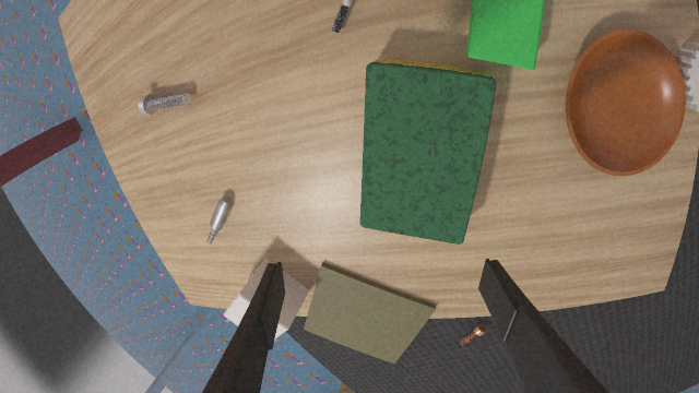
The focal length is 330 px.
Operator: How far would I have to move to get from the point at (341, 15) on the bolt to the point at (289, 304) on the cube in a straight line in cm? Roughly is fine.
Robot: 24
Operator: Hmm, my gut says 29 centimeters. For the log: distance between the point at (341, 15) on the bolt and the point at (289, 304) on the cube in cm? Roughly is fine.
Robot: 24
